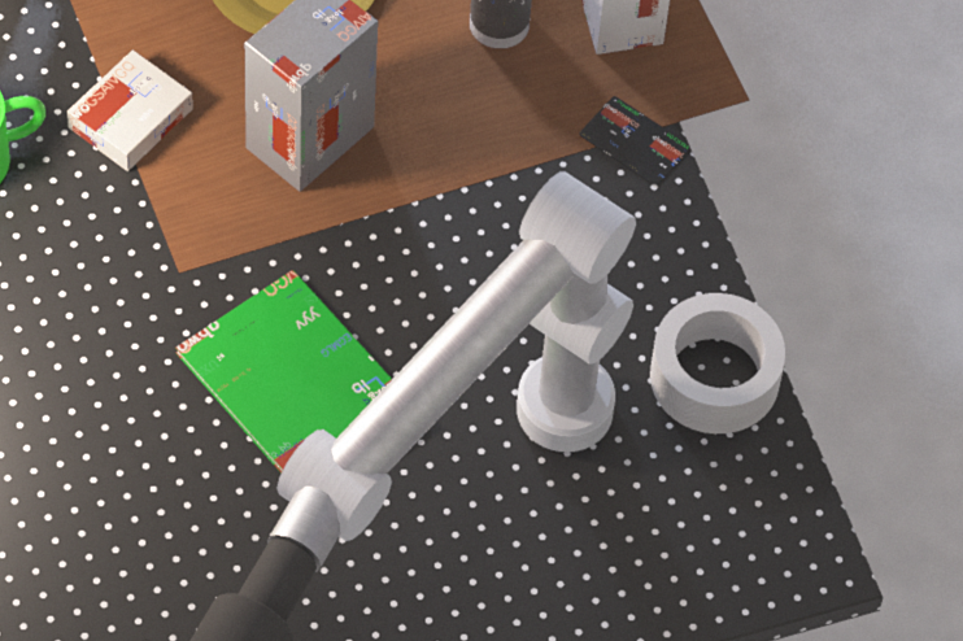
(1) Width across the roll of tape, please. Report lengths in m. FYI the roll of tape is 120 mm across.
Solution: 0.12
